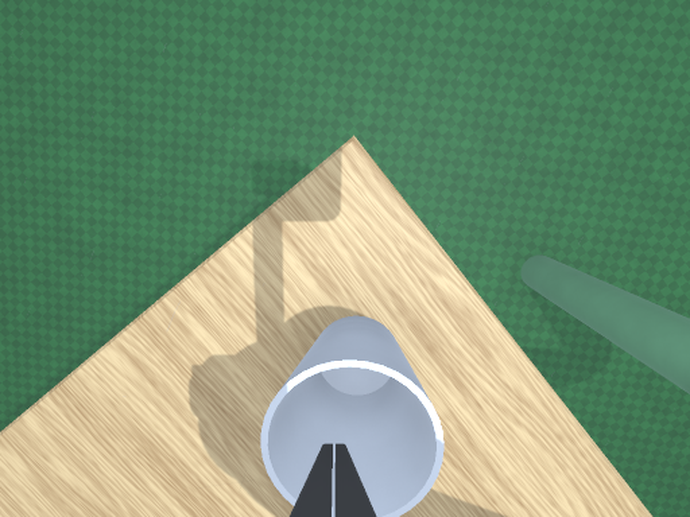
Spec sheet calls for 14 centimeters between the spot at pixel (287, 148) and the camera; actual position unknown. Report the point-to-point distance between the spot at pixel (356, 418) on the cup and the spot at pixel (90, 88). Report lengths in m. about 1.22 metres
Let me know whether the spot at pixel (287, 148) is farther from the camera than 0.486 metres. yes
